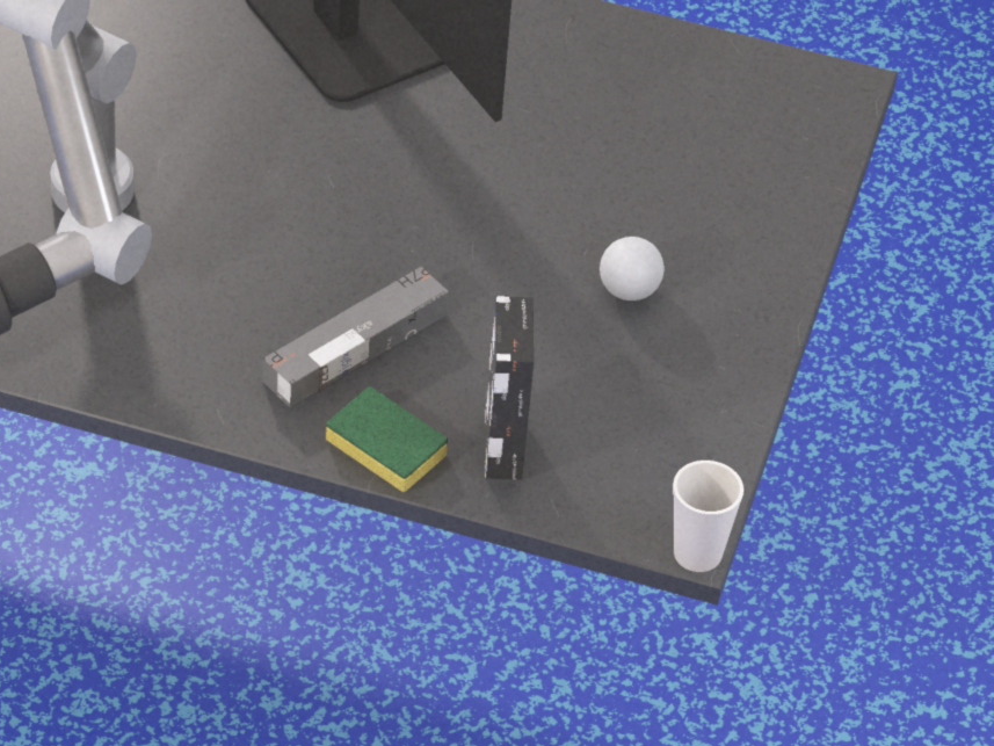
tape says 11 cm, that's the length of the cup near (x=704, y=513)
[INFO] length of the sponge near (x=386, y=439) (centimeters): 11
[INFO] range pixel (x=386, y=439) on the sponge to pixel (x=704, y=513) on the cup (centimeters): 35
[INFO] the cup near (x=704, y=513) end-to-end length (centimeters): 11
